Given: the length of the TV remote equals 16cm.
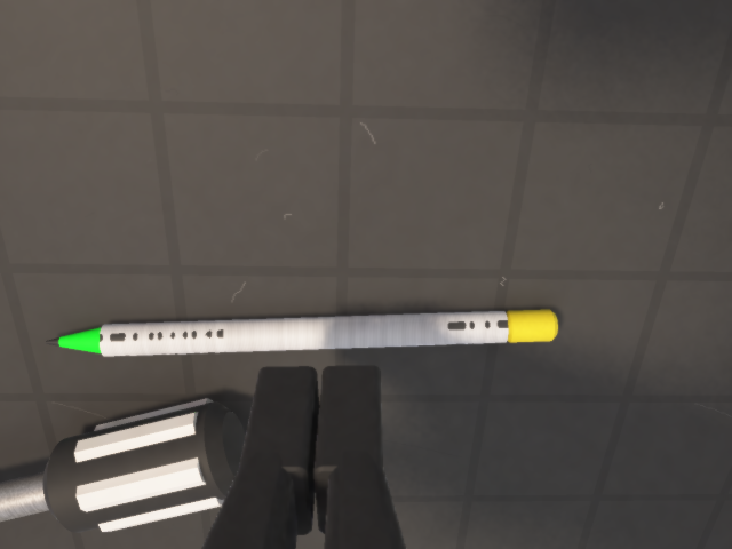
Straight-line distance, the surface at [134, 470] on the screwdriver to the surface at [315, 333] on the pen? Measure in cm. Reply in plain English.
Straight-line distance, the surface at [134, 470] on the screwdriver to the surface at [315, 333] on the pen: 4.9 cm.

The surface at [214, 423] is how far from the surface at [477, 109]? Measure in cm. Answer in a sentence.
In the real scene, the surface at [477, 109] and the surface at [214, 423] are separated by 8.7 cm, point to point.

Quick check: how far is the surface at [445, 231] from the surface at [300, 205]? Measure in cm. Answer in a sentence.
The vector from the surface at [445, 231] to the surface at [300, 205] has a length of 3.1 cm.

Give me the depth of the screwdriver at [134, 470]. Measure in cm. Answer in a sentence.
The screwdriver at [134, 470] has a depth from the camera of 14.9 cm.

